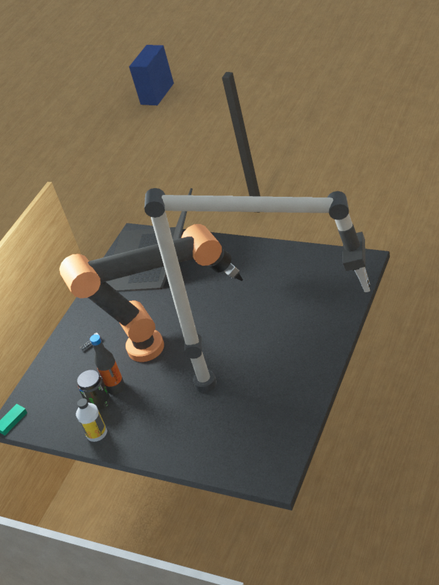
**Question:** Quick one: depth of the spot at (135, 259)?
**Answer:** That's 2.79 m.

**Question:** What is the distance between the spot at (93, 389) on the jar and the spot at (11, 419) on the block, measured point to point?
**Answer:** Roughly 0.3 m in a straight line.

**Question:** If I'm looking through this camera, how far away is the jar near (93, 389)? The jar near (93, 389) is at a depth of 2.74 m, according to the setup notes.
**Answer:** 2.74 m, going by the figure you gave.

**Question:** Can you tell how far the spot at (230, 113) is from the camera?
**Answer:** Depth: 4.41 m.

